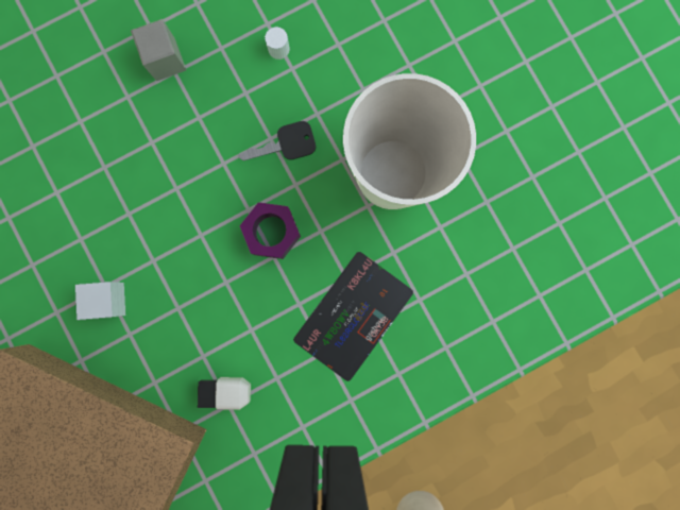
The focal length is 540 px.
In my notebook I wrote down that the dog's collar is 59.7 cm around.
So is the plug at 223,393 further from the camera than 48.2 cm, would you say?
no
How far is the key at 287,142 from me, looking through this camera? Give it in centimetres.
42.2 cm
